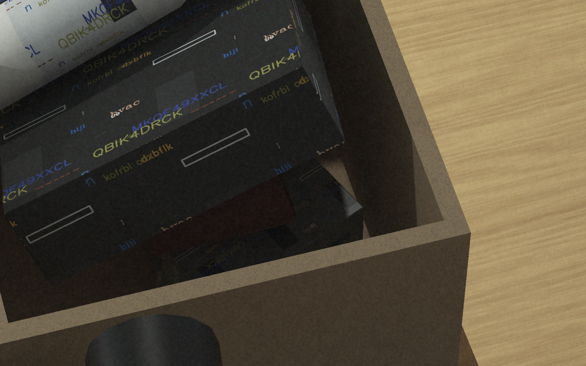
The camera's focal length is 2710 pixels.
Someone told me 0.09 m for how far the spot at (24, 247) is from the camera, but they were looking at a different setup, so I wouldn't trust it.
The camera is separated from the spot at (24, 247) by 1.92 m.
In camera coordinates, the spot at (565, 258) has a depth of 2.89 m.
